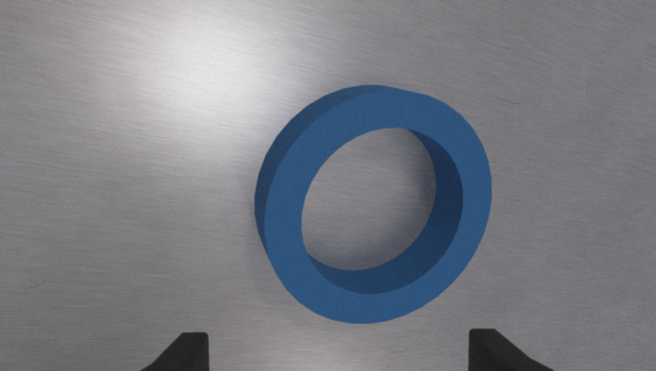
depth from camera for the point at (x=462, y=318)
Around 26.8 cm.
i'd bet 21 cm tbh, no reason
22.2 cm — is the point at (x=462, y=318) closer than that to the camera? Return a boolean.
False
